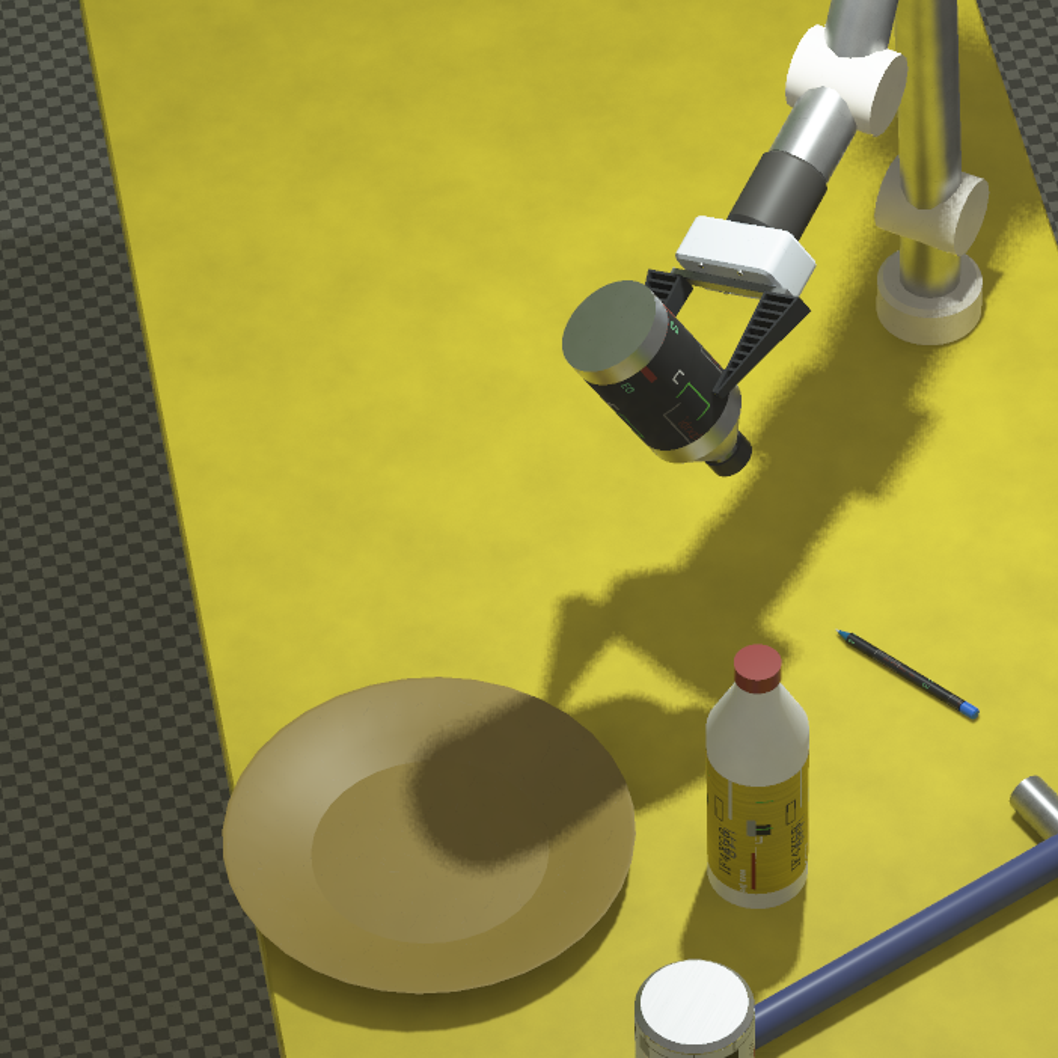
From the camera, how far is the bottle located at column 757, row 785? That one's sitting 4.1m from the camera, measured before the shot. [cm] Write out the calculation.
Distance ~ 410.0 cm (your figure)
No estimate is needed, so the answer is 410.0 cm.
